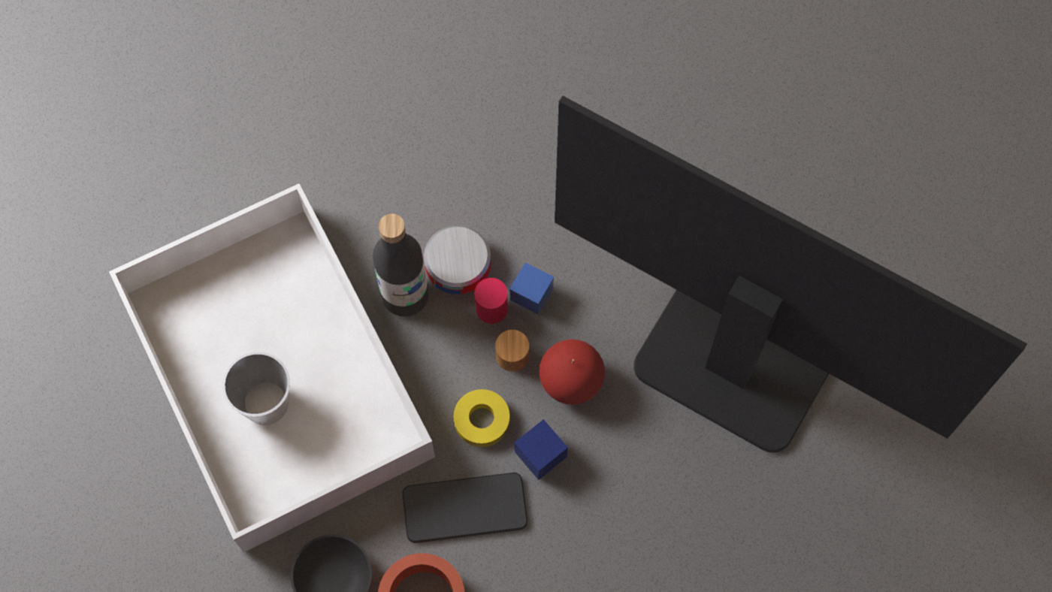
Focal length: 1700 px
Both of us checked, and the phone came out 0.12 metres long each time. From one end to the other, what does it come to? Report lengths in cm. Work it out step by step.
Actual size = 12.0 cm (your figure)
No estimate is needed, so the answer is 12.0 cm.
